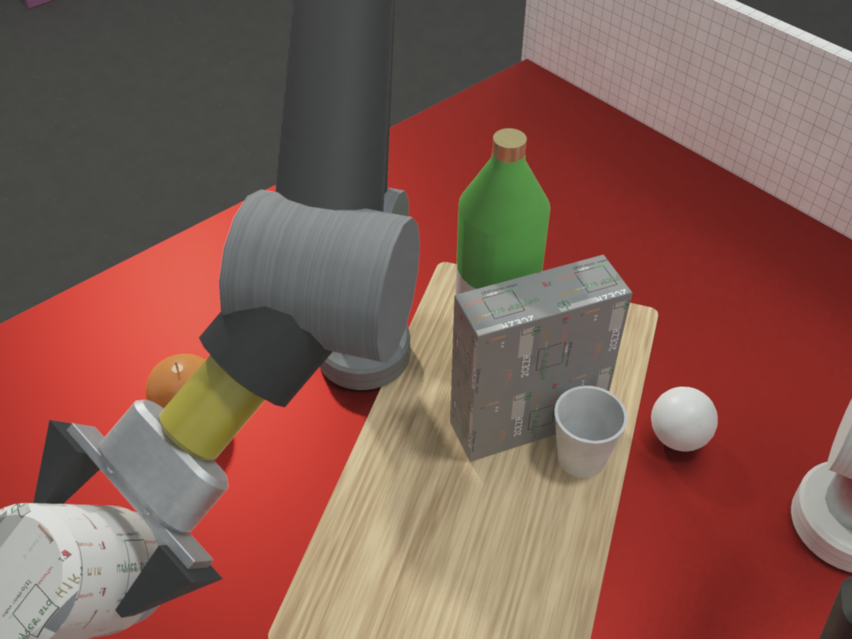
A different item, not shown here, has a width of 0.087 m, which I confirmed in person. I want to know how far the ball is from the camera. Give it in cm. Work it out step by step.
Physical span: about 6.4 cm
Endpoints: (653, 408), (715, 429)
Span in the image = sqrt((715 - 653)^2 + (429 - 408)^2) = 65 px
Focal length: about 930 px
Depth = focal length * physical span / span in the image = 930 * 6.4 / 65 = 91.6 cm
